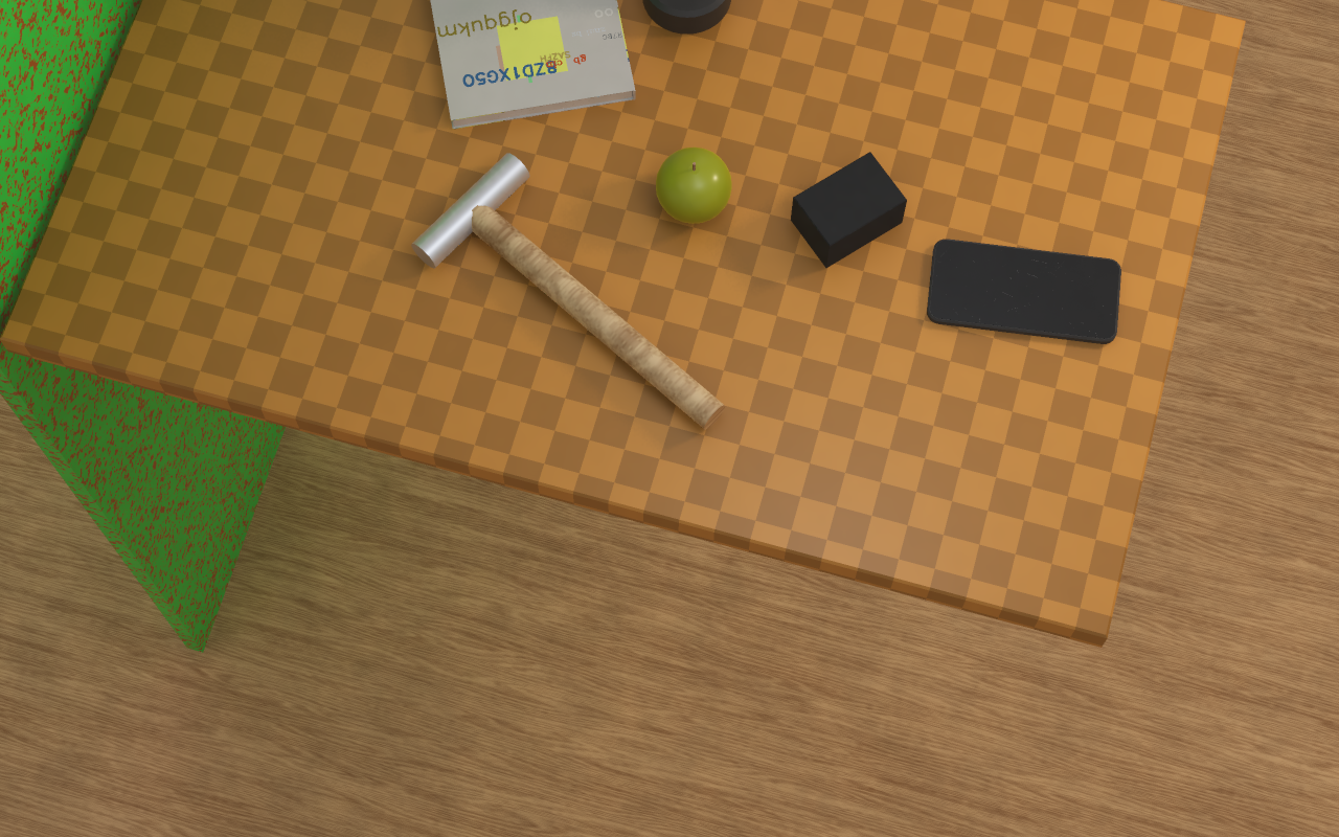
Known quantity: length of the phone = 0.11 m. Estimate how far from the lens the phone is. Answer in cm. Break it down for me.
Physical span = 11.0 cm (as stated)
Endpoints: (930, 280), (1118, 302)
Span in pixels = sqrt((1118 - 930)^2 + (302 - 280)^2) = 189 px
Focal length ≈ 2320 px
Depth = focal length * physical span / span in pixels = 2320 * 11.0 / 189 = 135.0 cm
